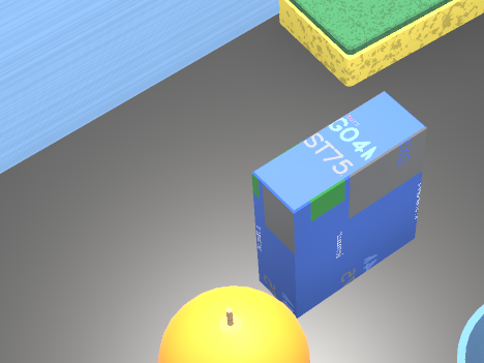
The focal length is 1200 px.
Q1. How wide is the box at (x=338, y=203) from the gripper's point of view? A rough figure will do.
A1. 0.1 m

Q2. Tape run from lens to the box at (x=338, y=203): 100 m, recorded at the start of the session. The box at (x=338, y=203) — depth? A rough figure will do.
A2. I think there's been a mix-up: it looks like 0.53 m, not 100 m.

